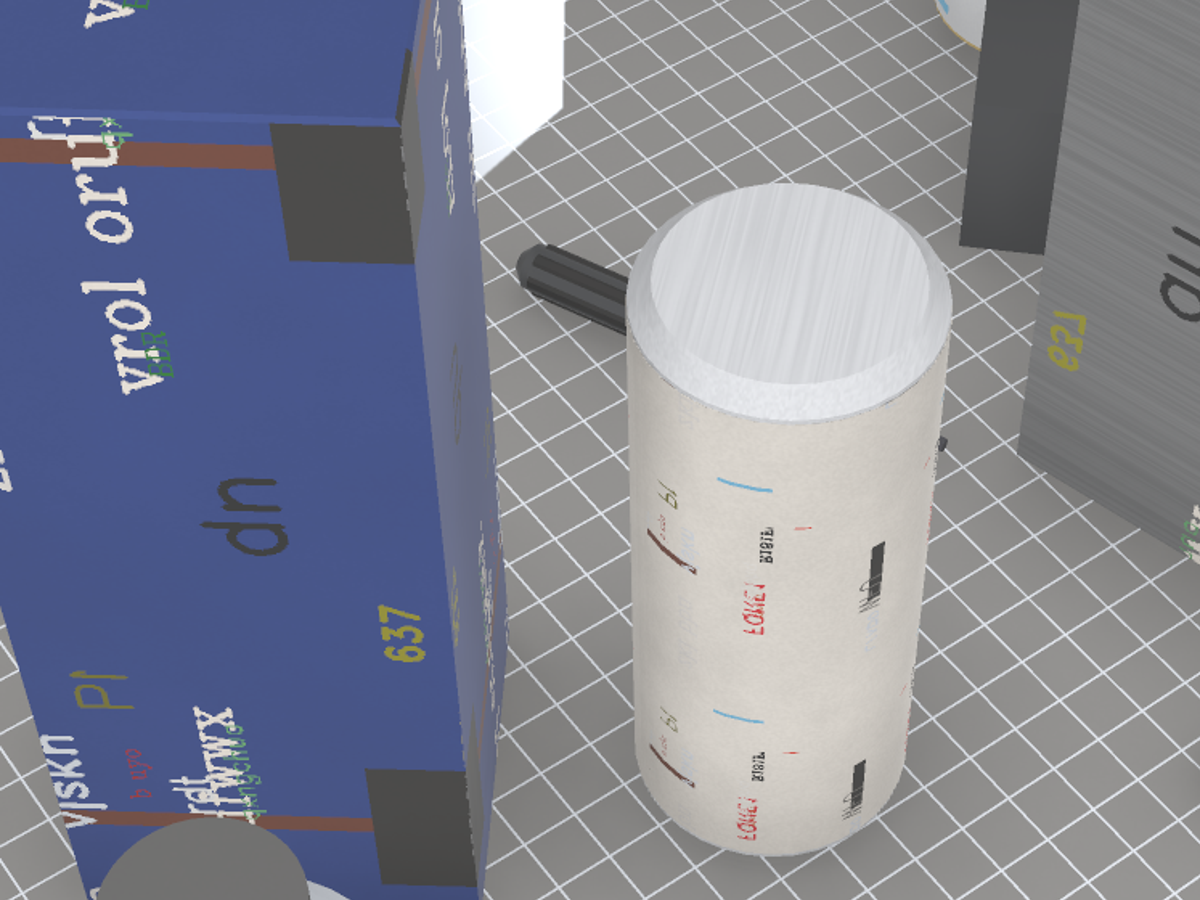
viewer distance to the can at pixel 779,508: 45 centimeters
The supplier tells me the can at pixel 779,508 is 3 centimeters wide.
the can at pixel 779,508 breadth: 3 centimeters
